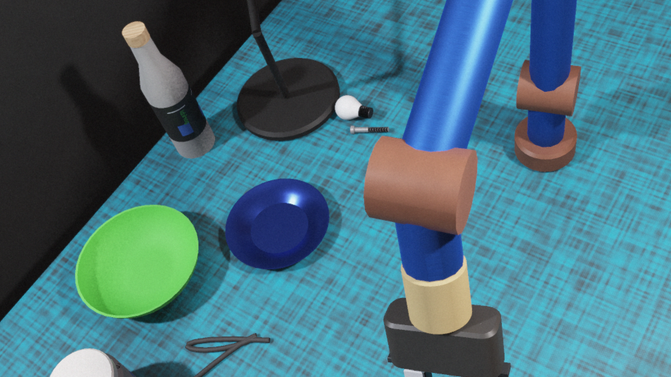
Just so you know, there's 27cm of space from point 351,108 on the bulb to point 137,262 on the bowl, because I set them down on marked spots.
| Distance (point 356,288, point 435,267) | 30cm |
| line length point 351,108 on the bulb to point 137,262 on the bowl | 27cm |
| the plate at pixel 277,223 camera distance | 74cm |
